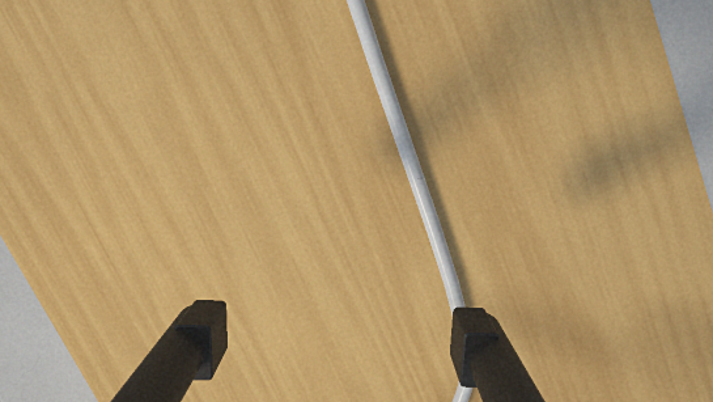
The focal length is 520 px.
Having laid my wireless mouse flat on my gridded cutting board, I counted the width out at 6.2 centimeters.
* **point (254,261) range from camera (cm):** 22.4
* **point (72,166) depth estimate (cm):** 22.9
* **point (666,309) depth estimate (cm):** 19.5
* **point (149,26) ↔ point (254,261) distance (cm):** 10.3
